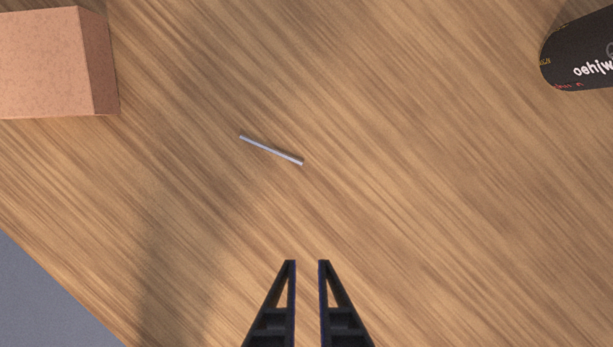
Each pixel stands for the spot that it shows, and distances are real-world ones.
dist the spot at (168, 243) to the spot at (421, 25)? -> Approx. 0.316 m
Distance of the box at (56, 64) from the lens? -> Approx. 0.255 m
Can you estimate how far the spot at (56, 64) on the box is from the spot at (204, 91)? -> Approx. 0.123 m
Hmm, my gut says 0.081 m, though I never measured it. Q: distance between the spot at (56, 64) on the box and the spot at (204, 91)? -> Approx. 0.123 m
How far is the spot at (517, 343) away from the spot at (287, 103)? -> Approx. 0.317 m
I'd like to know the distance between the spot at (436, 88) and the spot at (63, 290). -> Approx. 1.495 m
